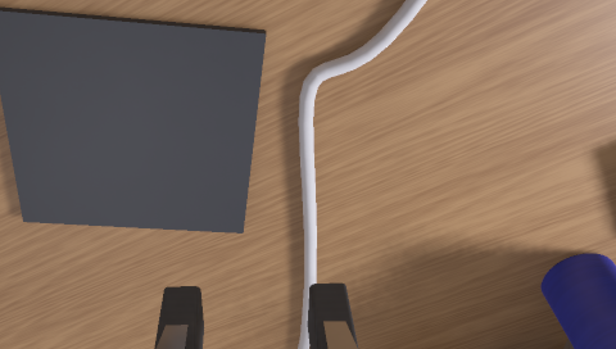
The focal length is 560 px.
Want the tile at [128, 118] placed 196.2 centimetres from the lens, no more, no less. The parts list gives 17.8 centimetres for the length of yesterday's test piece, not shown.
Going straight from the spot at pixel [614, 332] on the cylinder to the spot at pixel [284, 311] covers 13.5 centimetres.
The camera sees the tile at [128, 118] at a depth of 19.4 centimetres.
